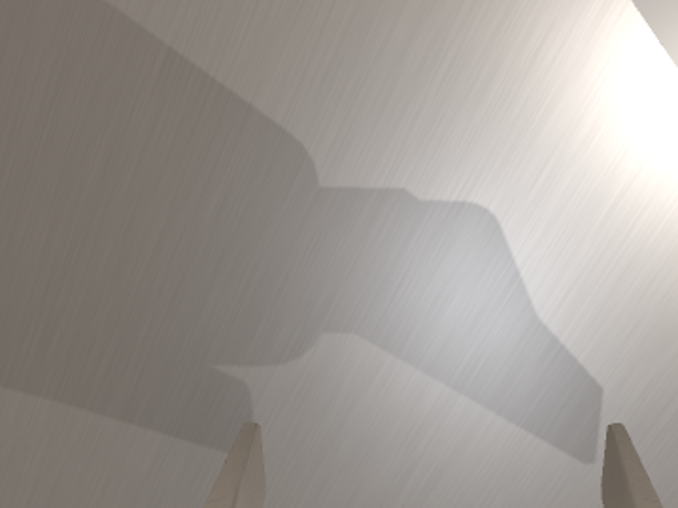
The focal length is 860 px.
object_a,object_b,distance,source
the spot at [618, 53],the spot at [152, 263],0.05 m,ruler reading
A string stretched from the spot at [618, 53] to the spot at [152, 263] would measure 0.05 m.
